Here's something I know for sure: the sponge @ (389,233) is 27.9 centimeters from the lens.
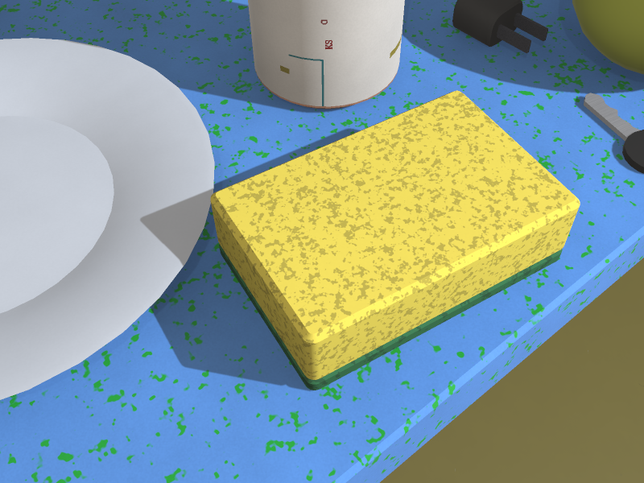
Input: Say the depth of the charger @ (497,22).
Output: about 39.4 centimeters
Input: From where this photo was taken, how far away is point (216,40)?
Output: about 41.5 centimeters
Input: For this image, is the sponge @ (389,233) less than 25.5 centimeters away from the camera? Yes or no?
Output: no
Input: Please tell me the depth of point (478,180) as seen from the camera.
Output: about 29.5 centimeters
